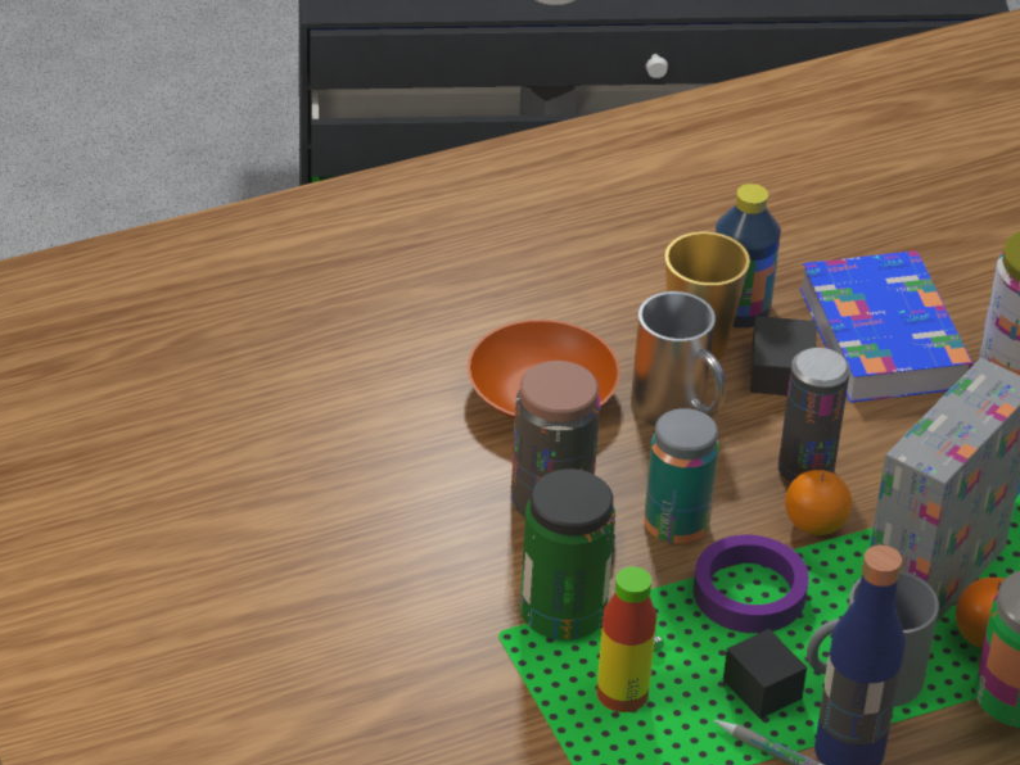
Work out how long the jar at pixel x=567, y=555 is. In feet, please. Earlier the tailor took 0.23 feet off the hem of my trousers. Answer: 0.5 feet
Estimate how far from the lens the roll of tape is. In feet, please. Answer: 9.1 feet
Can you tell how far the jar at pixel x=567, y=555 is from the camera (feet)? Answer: 8.8 feet
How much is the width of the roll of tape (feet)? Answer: 0.3 feet
